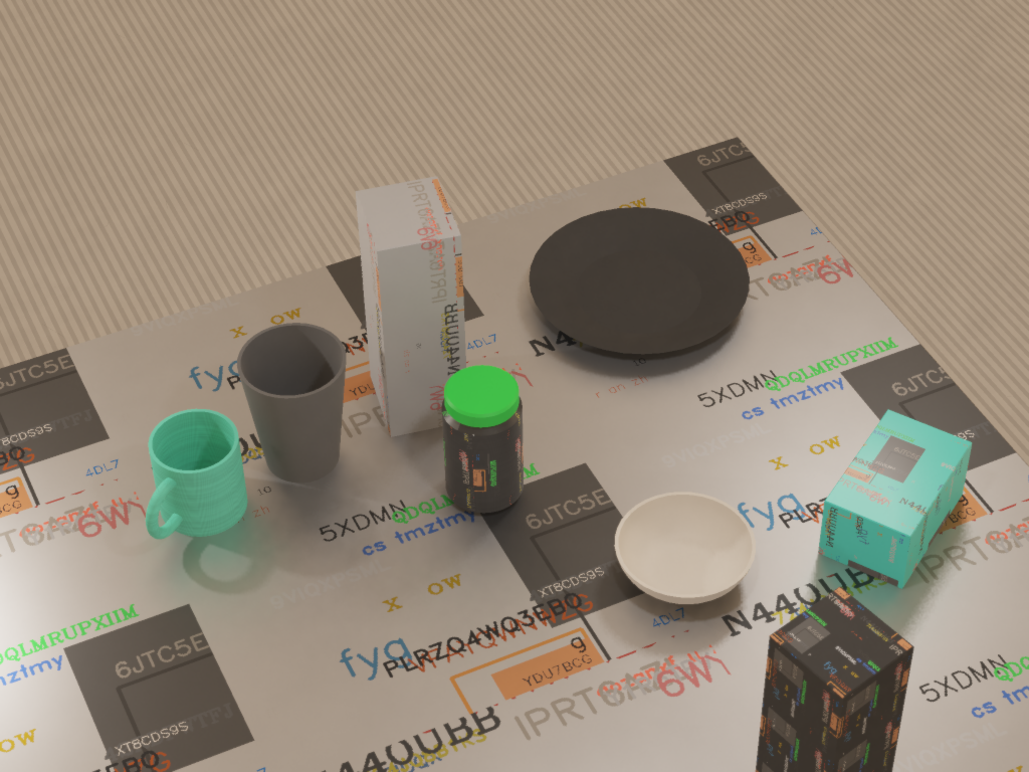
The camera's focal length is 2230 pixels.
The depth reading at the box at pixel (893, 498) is 1.76 meters.
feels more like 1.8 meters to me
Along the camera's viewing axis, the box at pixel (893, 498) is 1.76 meters out.
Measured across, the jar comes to 0.06 meters.
